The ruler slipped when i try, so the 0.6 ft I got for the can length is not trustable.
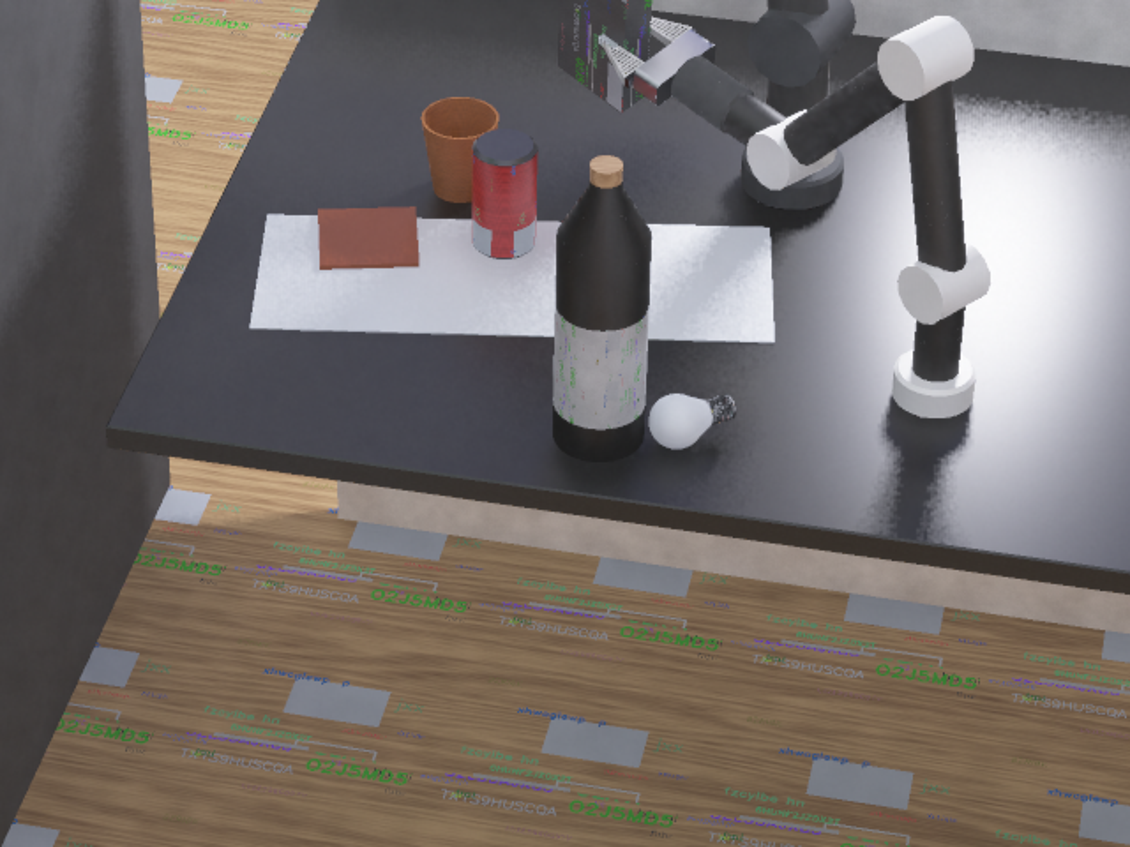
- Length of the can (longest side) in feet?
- Somewhere around 0.4 ft.
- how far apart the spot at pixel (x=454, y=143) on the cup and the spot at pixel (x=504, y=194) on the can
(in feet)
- Around 0.4 ft, point to point.
